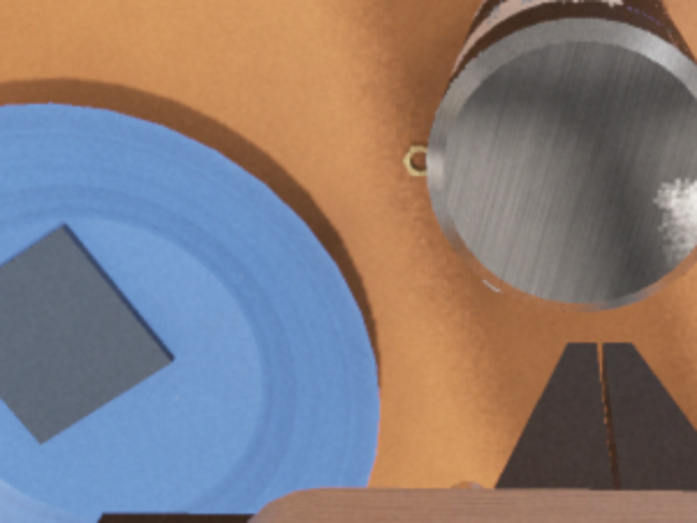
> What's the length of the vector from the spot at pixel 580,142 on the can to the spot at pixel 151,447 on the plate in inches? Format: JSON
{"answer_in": 9.4}
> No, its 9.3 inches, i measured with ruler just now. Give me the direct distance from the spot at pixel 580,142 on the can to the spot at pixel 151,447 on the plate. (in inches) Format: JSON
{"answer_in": 9.3}
